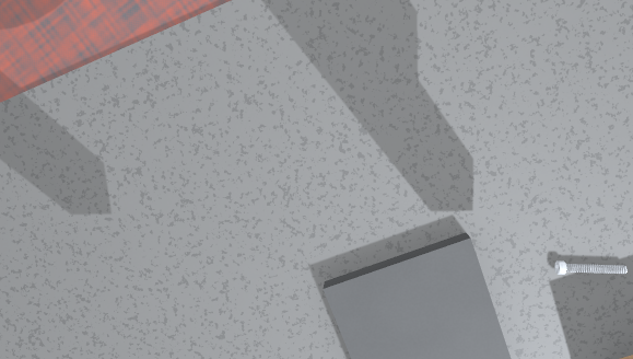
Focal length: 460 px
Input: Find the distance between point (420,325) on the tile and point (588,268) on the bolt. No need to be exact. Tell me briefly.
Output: About 6 centimeters apart.
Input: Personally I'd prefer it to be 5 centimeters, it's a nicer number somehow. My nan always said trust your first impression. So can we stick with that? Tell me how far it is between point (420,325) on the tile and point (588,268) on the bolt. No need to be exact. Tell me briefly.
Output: About 6 centimeters apart.
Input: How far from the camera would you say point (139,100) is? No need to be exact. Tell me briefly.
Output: Roughly 16 centimeters from the viewpoint.
